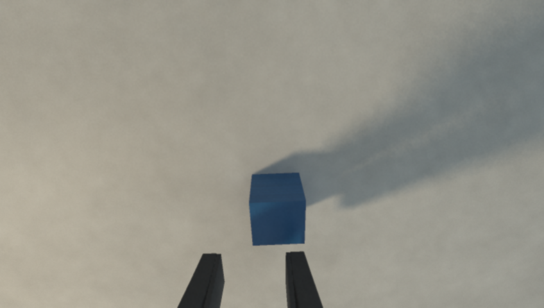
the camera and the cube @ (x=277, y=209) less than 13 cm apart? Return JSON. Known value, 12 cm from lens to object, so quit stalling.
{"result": true}

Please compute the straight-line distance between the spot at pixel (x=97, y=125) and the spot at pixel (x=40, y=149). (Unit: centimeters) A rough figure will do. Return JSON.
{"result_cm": 4}

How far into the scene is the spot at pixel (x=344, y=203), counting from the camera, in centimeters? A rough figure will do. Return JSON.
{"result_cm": 15}

